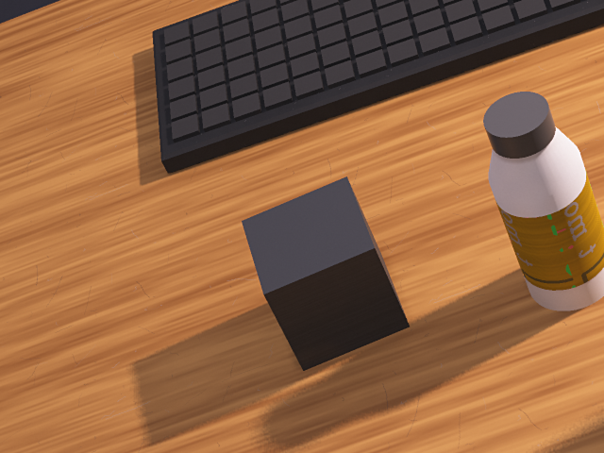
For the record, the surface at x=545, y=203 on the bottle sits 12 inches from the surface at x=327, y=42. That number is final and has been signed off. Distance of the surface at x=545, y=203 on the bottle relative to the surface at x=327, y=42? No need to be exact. 12 inches.
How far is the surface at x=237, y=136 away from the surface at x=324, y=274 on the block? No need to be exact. 8 inches.
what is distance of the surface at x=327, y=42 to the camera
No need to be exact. 45 inches.
